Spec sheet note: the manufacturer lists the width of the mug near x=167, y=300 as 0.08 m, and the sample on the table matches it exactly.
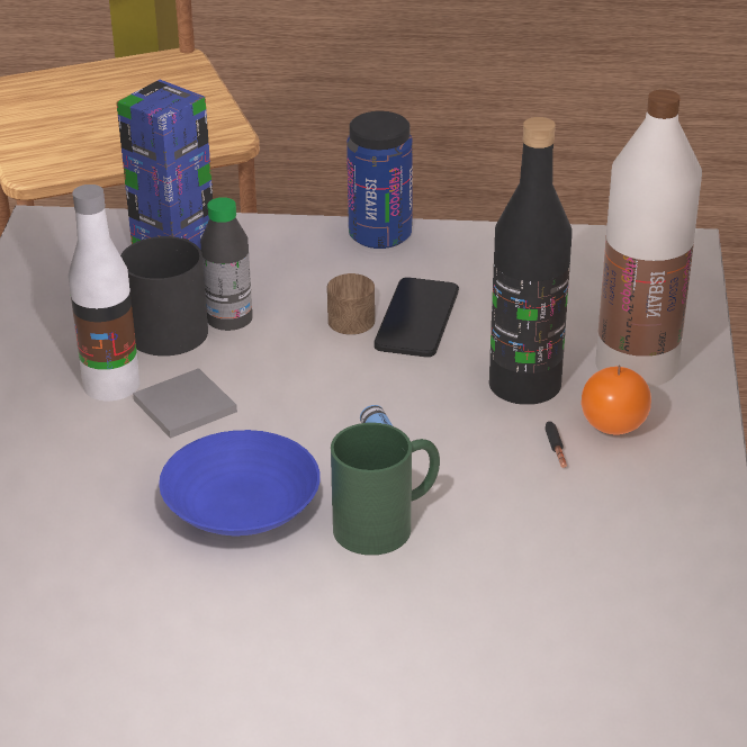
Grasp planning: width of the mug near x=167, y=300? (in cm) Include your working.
Actual size ≈ 8.0 cm, as given
No estimate is needed, so the answer is 8.0 cm.
